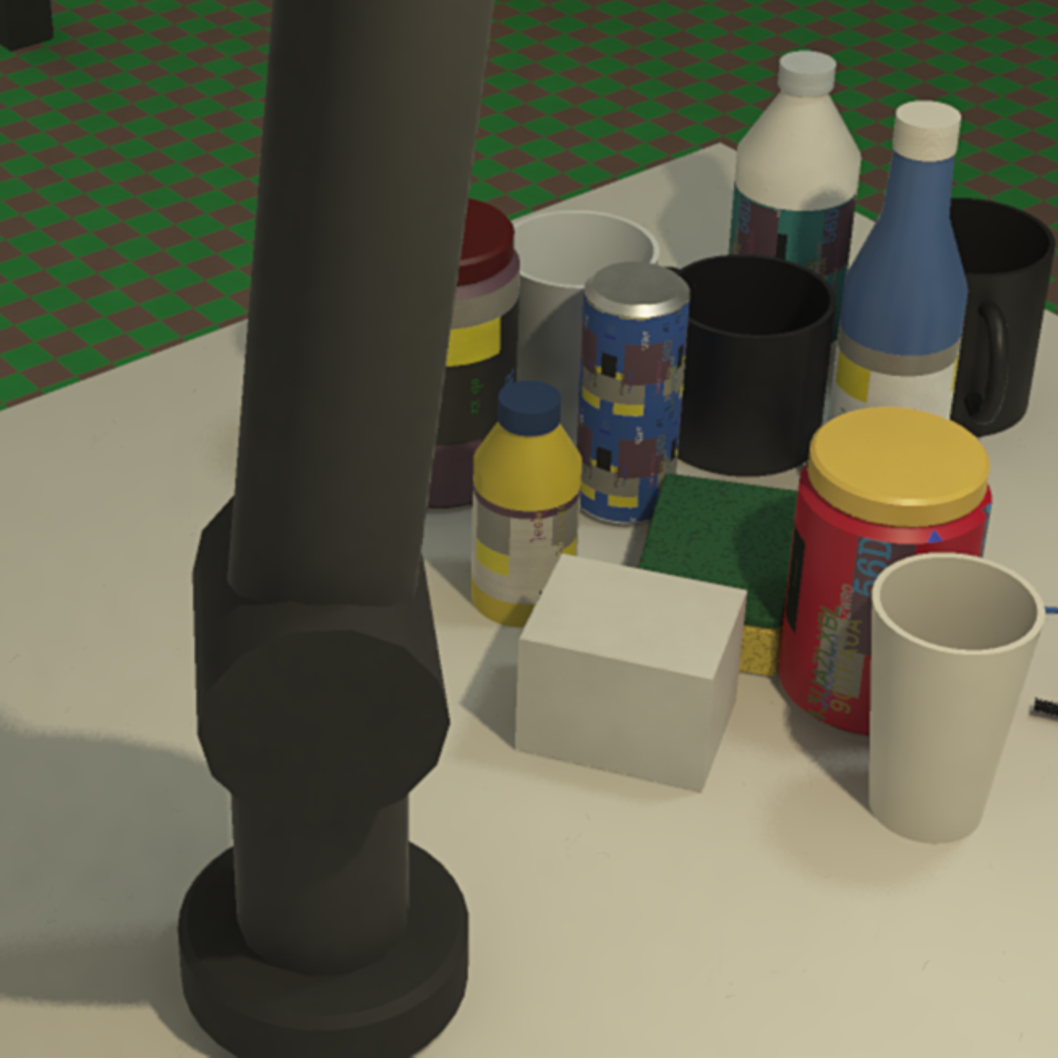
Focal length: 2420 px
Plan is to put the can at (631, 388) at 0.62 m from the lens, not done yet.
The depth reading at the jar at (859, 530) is 1.07 m.
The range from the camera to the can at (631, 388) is 1.225 m.
